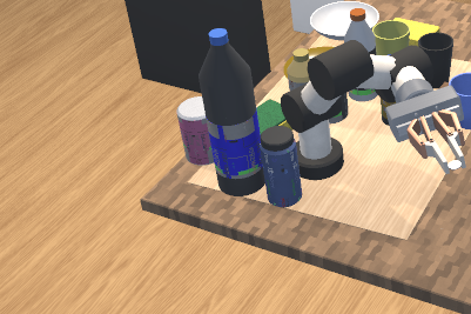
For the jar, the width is 0.06 m.
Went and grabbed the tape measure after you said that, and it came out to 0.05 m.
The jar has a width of 0.05 m.
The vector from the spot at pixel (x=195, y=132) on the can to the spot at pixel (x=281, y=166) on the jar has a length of 0.19 m.
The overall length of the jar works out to 0.13 m.
